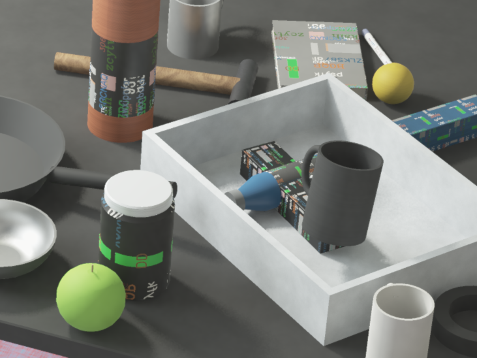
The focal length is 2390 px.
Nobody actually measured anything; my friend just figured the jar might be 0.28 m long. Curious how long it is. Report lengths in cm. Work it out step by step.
Depth ≈ 287.5 cm
Opposite edges: (133, 300), (139, 171)
Size in pixels = √((139 − 133)² + (300 − 171)²) = 129 px
True size = depth × size in pixels ÷ focal length = 287.5 × 129 ÷ 2390 = 15.5 cm
